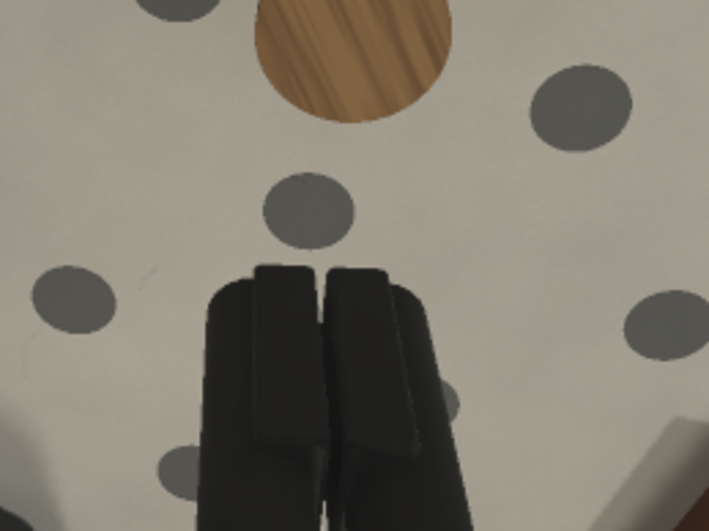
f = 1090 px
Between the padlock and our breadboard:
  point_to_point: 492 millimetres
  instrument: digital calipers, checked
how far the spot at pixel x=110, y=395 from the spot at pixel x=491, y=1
115 millimetres
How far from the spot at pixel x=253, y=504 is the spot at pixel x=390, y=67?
78 millimetres
